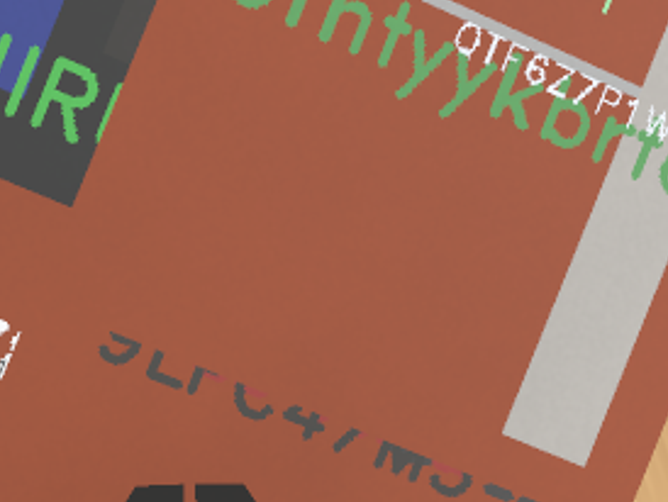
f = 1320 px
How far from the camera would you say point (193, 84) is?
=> Approximately 0.135 metres.
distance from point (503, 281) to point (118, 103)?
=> 0.045 metres
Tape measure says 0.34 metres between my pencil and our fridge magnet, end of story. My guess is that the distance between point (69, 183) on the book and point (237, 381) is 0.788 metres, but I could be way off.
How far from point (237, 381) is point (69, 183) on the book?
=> It comes to 0.027 metres.
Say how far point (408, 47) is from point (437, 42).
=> Close to 0.003 metres.
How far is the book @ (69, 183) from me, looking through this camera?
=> I'd say 0.132 metres.
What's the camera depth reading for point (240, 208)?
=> The camera is 0.136 metres from point (240, 208).
